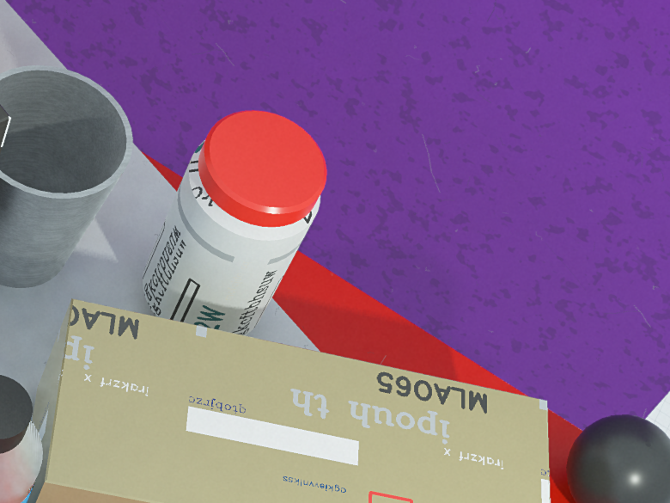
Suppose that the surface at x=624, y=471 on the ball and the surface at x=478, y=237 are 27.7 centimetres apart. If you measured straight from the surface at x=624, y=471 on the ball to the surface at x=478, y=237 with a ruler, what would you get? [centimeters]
27.7
